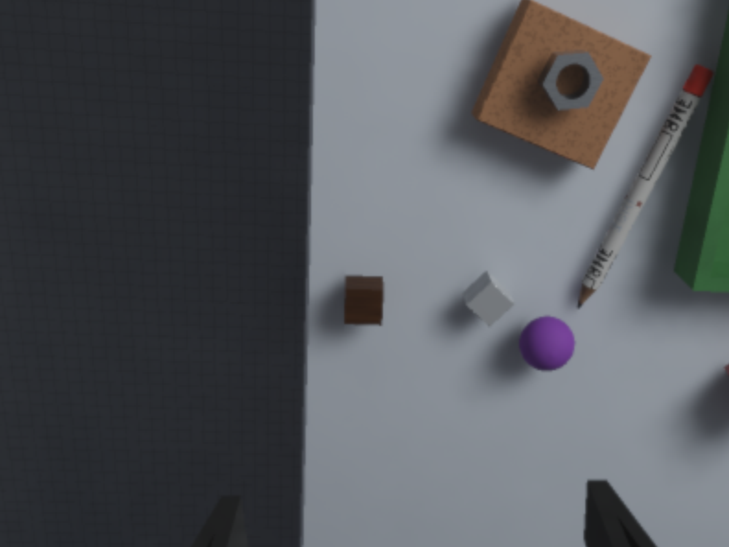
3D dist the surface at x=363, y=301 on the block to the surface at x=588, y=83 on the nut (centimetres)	16.1
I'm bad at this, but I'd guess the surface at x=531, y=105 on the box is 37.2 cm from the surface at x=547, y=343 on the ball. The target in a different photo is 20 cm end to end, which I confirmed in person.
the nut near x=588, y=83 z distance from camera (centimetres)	42.4
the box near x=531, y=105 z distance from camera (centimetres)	43.8
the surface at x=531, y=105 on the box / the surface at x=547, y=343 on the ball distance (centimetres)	12.9
